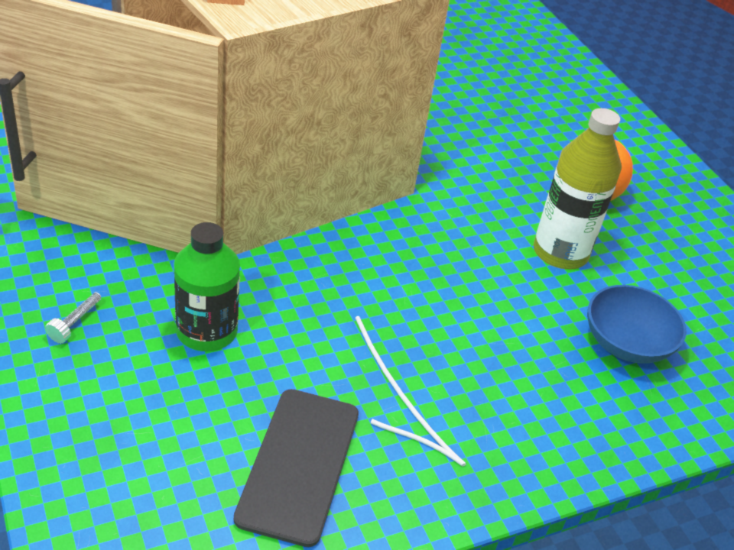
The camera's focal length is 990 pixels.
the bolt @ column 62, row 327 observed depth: 37.7 in
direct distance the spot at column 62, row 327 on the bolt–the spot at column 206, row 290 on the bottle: 6 in
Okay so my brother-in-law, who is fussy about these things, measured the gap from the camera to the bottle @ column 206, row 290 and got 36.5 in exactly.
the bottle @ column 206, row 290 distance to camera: 36.5 in
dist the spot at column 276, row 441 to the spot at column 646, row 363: 15.5 in
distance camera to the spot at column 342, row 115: 41.3 in
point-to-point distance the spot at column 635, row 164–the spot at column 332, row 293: 19.2 in
